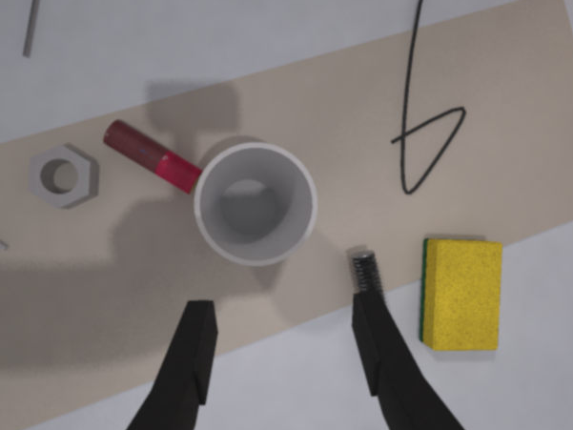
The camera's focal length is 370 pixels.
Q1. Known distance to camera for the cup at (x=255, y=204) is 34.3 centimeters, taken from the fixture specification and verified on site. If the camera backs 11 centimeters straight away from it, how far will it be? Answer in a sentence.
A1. That would be 45.3 centimeters.

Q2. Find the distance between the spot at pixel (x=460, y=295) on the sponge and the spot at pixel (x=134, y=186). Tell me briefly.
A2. 31.3 centimeters

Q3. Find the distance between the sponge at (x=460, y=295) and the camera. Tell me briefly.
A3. 35 centimeters from the camera.

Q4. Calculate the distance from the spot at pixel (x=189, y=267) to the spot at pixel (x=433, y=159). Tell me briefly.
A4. 25.9 centimeters

